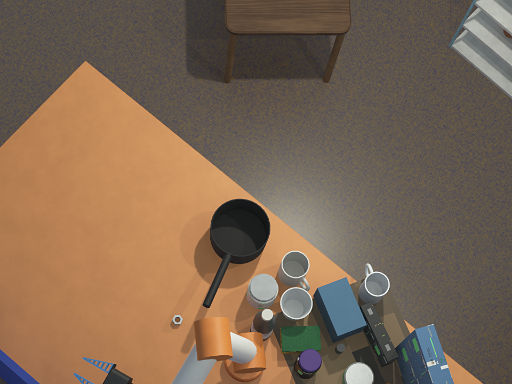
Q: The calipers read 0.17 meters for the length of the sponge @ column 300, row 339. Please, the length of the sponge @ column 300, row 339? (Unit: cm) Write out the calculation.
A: Actual size ≈ 17.0 cm, as given
There's nothing to calculate: the length is 17.0 cm.
